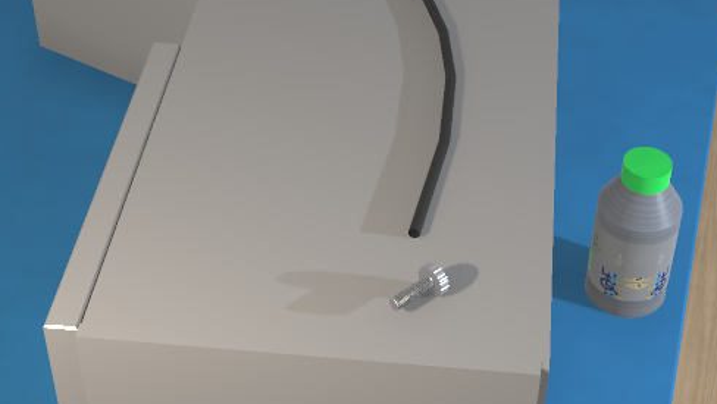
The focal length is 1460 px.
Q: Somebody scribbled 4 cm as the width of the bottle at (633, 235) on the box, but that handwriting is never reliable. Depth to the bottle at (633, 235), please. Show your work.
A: True size ≈ 5.2 cm
Edges: (593, 225), (676, 238)
Apparent size = √((676 − 593)² + (238 − 225)²) = 84 px
Distance = focal length × true size ÷ apparent size = 1460 × 5.2 ÷ 84 = 90.4 cm
